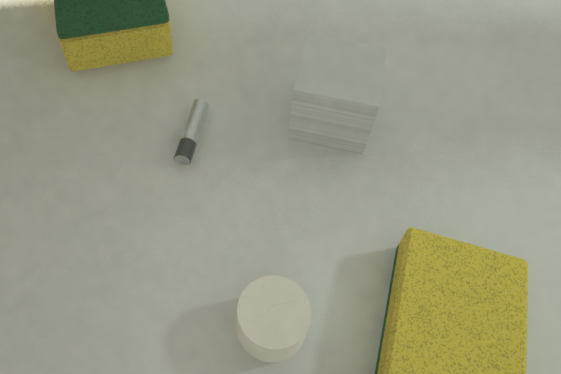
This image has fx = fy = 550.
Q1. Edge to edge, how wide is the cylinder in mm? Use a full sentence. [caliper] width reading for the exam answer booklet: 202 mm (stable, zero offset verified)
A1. The cylinder measures 34 mm across.

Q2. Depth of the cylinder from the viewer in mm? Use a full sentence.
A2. The cylinder is at a depth of 255 mm.

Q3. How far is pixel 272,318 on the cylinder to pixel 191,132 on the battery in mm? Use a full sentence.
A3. Going straight from pixel 272,318 on the cylinder to pixel 191,132 on the battery covers 124 mm.

